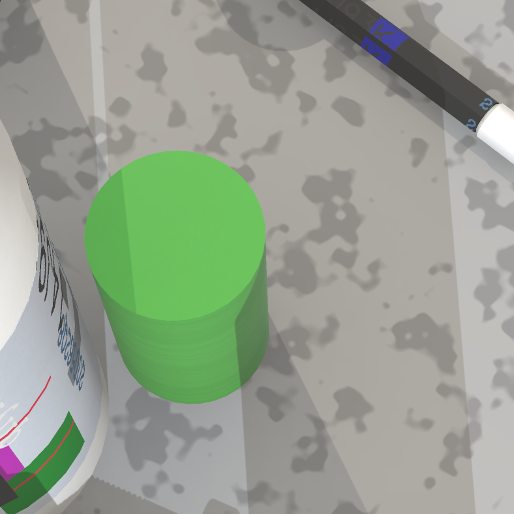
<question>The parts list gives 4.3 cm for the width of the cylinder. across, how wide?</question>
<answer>4.3 cm</answer>
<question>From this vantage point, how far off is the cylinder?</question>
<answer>39.3 cm</answer>
